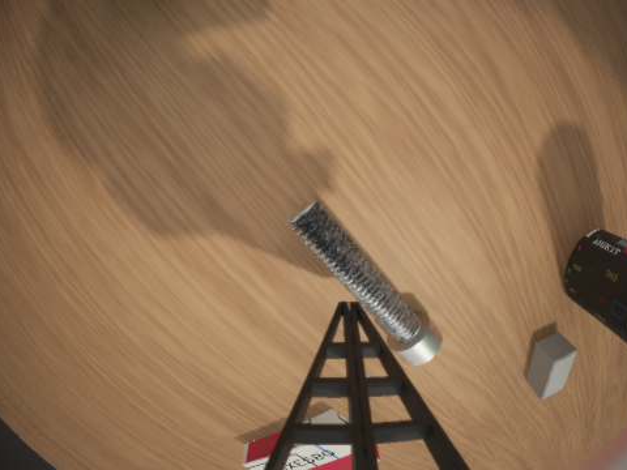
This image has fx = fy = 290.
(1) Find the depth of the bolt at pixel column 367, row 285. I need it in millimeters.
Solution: 118 mm
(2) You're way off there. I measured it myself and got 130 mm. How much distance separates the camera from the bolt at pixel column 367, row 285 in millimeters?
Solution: 130 mm
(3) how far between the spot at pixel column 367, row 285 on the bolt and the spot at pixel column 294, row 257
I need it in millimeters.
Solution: 40 mm
